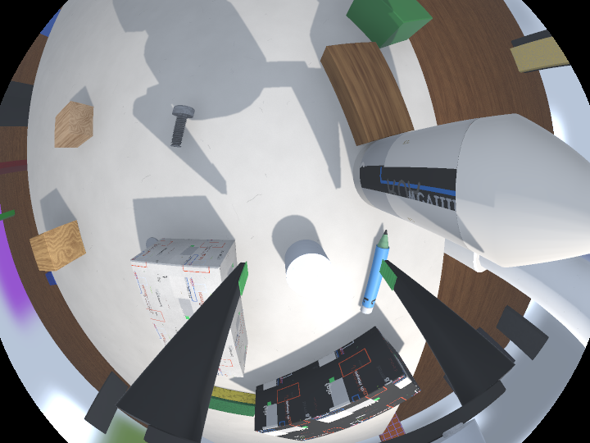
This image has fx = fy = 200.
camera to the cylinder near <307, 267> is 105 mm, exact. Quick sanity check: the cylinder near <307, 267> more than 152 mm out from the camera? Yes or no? no
